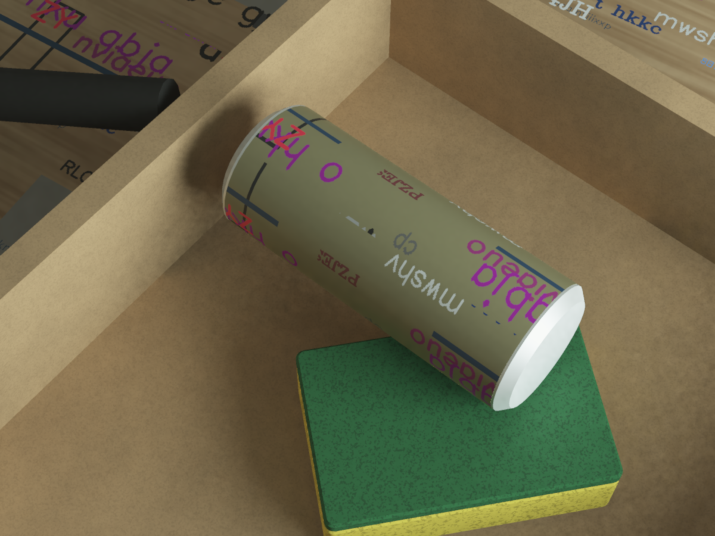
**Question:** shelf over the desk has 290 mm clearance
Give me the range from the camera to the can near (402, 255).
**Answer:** Around 445 mm.

